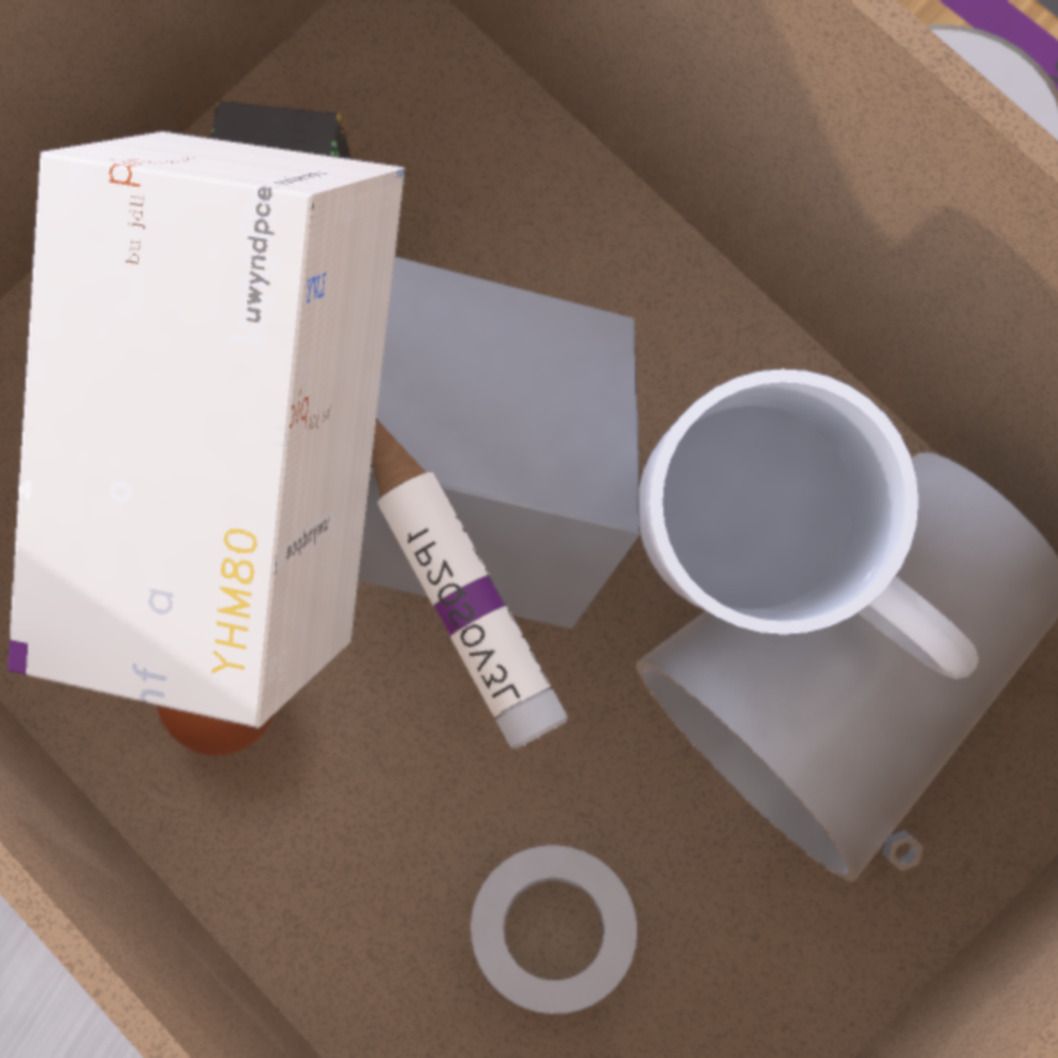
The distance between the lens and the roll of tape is 66.1 cm.
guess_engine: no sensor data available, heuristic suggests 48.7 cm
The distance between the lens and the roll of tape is 66.1 cm.
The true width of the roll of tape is 5.1 cm.
